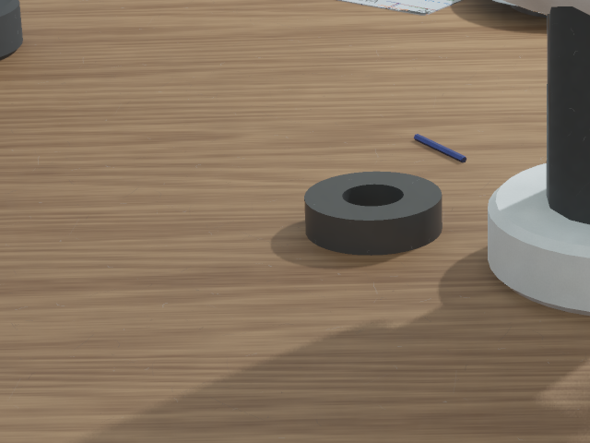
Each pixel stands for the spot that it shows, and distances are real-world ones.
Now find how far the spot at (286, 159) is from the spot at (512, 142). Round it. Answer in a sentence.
They're about 13 centimetres apart.

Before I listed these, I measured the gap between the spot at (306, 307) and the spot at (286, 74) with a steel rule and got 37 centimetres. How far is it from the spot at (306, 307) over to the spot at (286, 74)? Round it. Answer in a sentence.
The answer is 37 centimetres.

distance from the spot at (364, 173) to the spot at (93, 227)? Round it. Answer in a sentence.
It comes to 15 centimetres.

